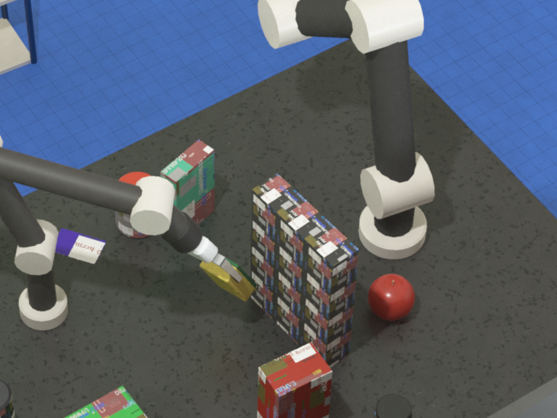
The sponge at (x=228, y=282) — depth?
10.6 ft.

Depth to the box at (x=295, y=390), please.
10.2 ft.

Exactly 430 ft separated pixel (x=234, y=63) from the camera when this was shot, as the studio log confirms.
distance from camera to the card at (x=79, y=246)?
11.5 ft.

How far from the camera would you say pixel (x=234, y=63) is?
About 16.1 ft, going by the photo. Is 430 ft a typo?

